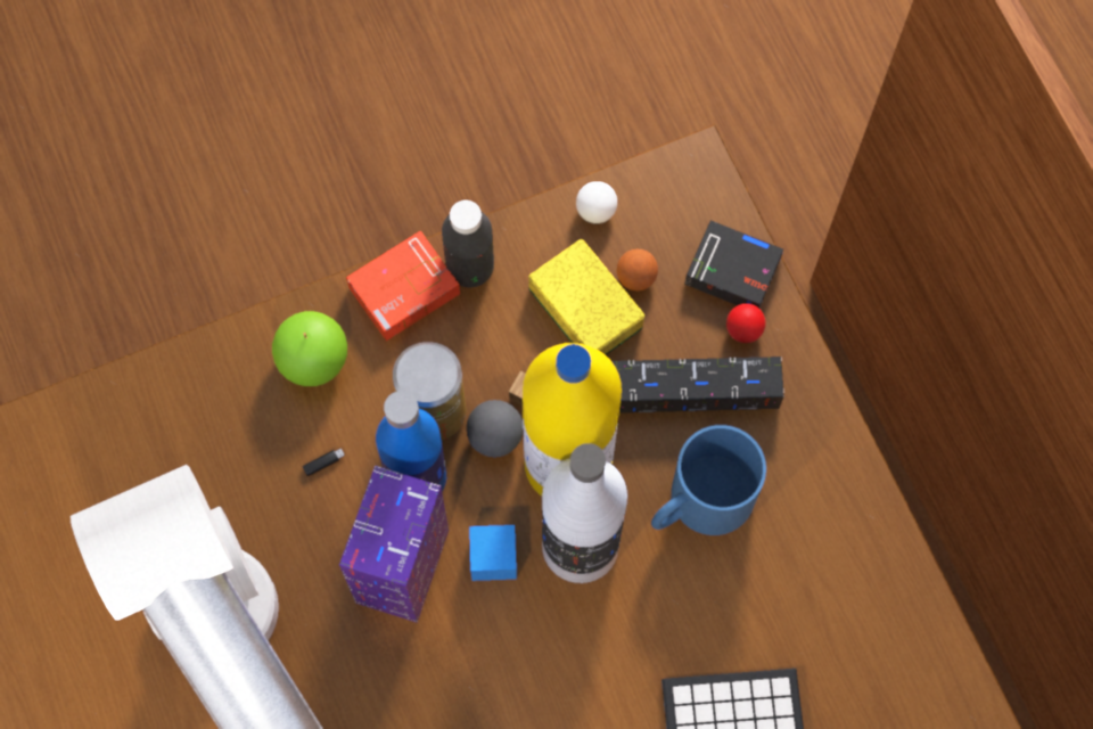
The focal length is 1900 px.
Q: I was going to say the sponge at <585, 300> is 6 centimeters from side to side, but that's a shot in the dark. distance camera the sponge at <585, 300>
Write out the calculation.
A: Physical span ≈ 7.4 cm
Endpoints: (558, 324), (614, 279)
Span in the image = √((614 - 558)² + (324 - 279)²) = 72 px
Depth = focal length · physical span / span in the image = 1900 · 7.4 / 72 = 195.3 cm
